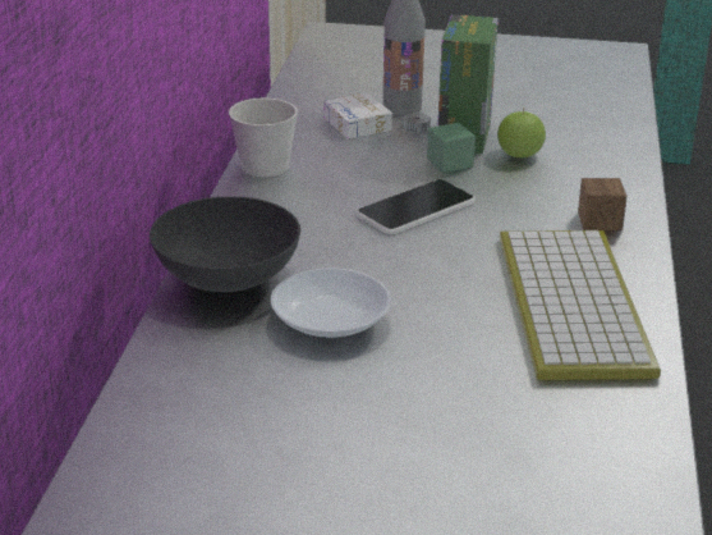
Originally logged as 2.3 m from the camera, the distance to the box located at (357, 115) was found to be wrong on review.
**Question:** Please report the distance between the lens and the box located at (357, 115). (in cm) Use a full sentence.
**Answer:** Relative to the camera, the box located at (357, 115) sits at a depth of 184.6 cm.

